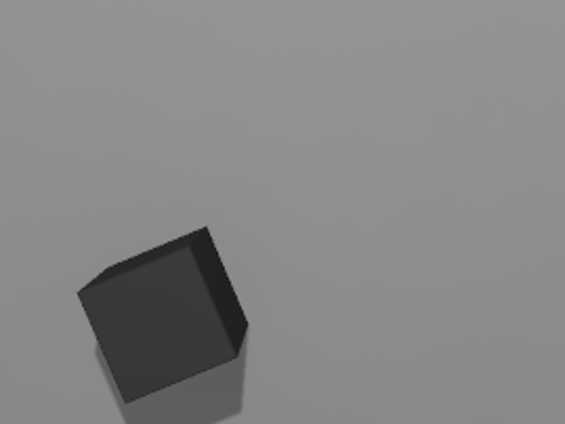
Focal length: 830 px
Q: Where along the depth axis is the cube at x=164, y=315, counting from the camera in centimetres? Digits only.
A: 20
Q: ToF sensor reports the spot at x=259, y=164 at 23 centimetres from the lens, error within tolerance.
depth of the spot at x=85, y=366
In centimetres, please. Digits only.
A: 24
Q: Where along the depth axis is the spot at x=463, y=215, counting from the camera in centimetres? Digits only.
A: 23
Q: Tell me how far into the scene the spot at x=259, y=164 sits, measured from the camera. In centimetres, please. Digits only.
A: 23
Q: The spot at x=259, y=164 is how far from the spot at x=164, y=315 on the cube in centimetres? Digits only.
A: 5
